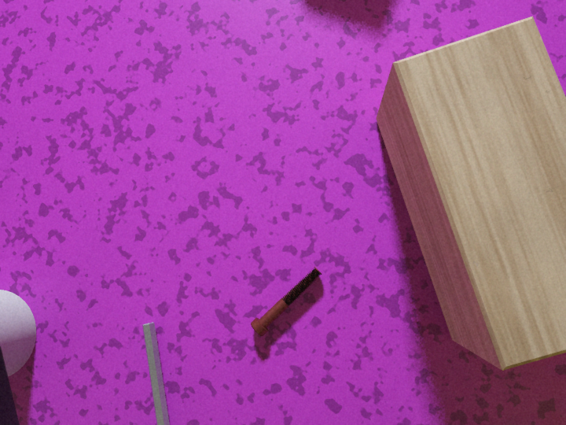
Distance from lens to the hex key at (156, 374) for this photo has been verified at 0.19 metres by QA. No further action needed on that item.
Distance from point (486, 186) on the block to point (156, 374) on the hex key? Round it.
about 0.14 metres

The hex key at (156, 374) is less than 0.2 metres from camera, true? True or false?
true

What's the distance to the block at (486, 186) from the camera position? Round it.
about 0.13 metres

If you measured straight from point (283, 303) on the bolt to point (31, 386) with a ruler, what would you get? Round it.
about 0.11 metres

